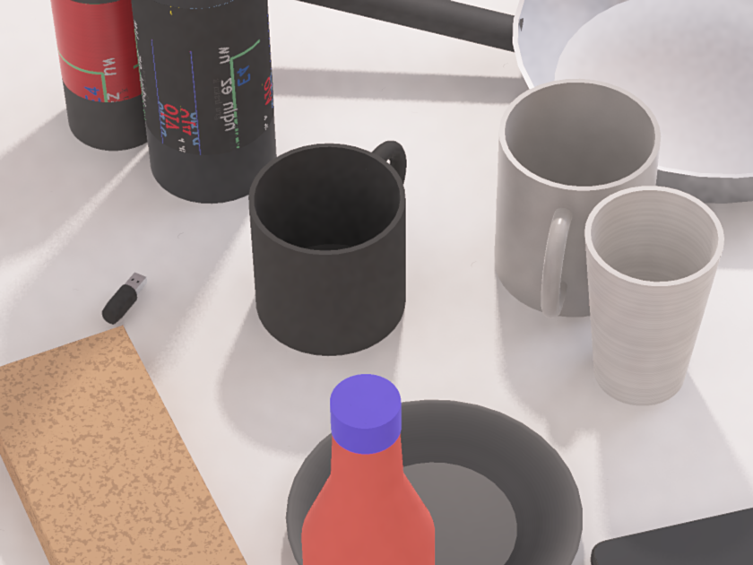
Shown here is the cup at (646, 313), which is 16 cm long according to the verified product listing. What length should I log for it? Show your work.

Physical size = 16.0 cm, as given
There's nothing to calculate: the length is 16.0 cm.
